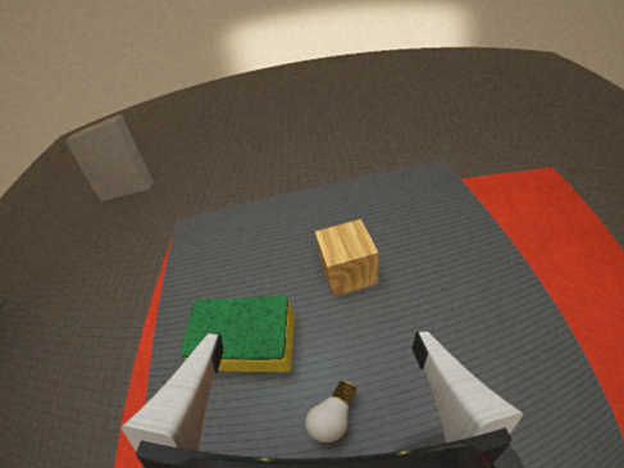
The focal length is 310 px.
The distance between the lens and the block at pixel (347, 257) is 293 mm.
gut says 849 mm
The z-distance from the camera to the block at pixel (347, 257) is 293 mm.
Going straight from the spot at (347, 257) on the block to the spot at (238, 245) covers 166 mm.
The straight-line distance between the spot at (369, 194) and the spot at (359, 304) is 179 mm.
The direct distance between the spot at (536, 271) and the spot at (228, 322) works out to 335 mm.
